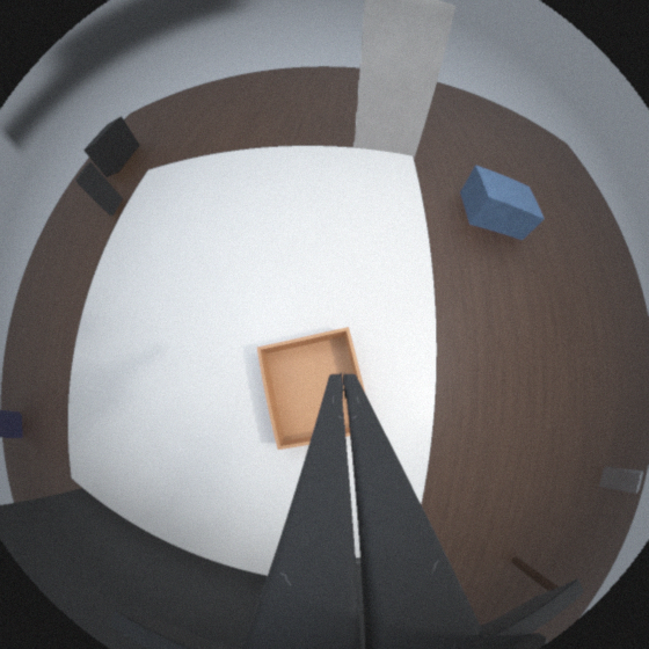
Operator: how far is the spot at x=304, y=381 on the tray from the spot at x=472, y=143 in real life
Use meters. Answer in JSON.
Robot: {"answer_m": 2.681}
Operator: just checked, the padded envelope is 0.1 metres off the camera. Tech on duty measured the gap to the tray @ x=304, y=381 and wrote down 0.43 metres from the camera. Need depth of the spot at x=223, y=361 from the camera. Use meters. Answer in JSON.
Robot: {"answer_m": 0.445}
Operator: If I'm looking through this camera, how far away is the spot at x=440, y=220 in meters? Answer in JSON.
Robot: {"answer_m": 1.301}
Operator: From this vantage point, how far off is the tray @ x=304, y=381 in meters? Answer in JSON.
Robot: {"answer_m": 0.43}
